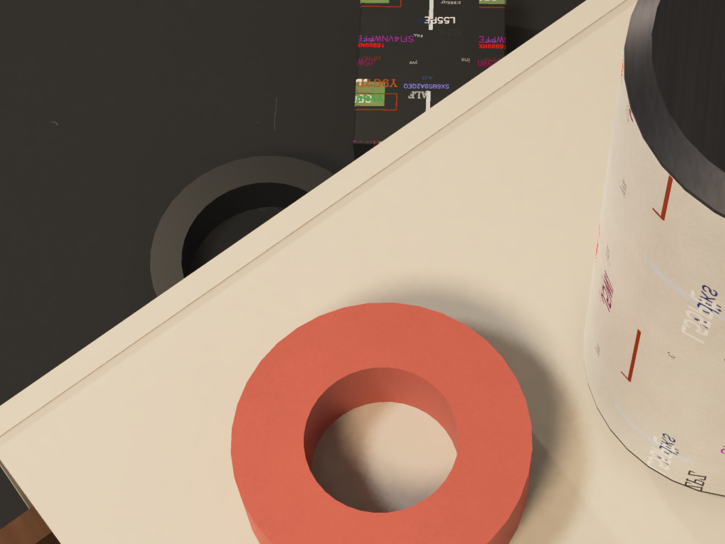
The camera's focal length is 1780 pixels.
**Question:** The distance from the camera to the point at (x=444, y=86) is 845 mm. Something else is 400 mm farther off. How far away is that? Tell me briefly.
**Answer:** It works out to 1245 mm.

